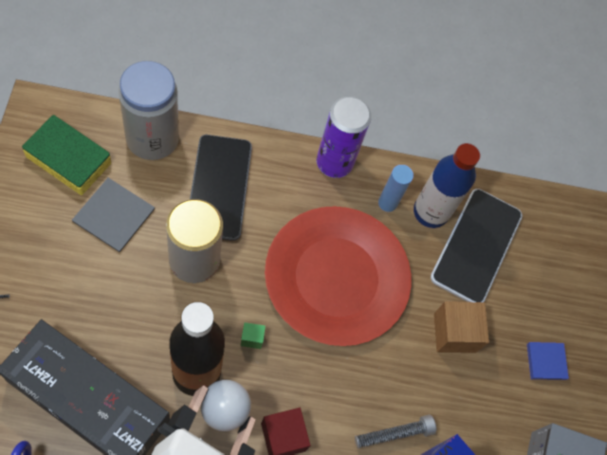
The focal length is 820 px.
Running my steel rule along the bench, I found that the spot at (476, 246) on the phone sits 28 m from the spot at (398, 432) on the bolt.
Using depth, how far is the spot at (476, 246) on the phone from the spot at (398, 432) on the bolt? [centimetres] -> Roughly 28.2 centimetres. The 28 m figure must have the wrong number or unit.
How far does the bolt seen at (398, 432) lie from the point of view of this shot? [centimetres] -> 99.6 centimetres
